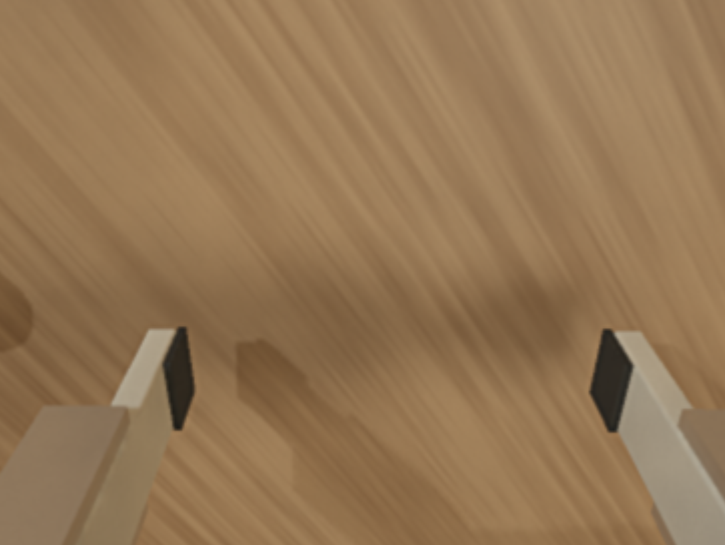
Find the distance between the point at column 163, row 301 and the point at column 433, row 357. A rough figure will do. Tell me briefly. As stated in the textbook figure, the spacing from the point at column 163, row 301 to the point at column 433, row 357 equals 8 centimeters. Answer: It's 8 centimeters.
